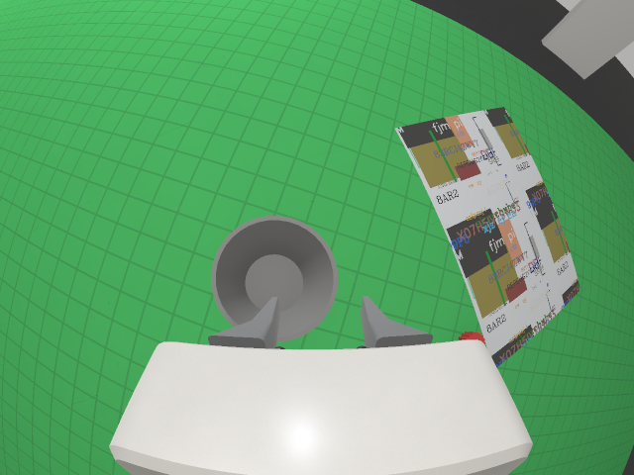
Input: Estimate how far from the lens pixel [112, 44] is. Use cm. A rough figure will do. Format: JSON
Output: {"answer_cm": 29}
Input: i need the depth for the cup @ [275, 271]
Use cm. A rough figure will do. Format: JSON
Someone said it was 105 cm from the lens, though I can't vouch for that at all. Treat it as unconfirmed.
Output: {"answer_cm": 26}
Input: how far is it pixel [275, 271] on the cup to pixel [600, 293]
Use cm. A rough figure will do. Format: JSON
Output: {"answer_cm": 51}
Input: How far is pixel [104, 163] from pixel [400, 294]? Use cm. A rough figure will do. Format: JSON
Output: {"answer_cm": 34}
